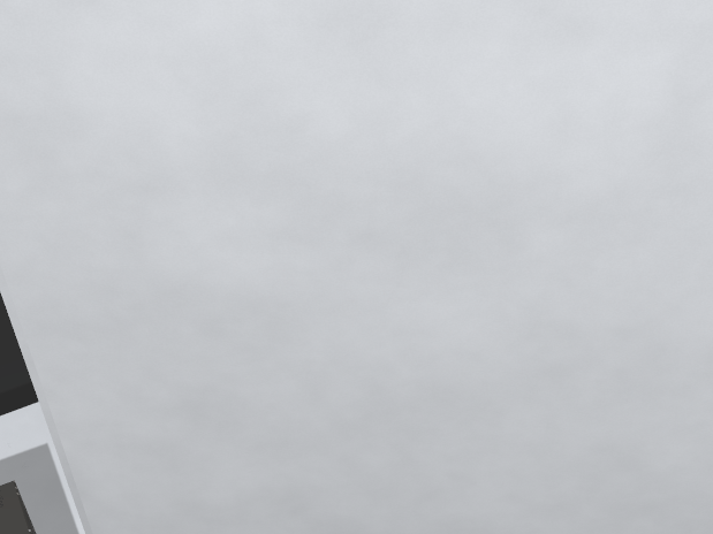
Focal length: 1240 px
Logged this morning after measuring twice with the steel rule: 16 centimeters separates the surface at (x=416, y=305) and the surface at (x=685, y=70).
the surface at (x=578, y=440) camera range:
61.1 centimeters
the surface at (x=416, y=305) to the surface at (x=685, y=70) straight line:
16 centimeters
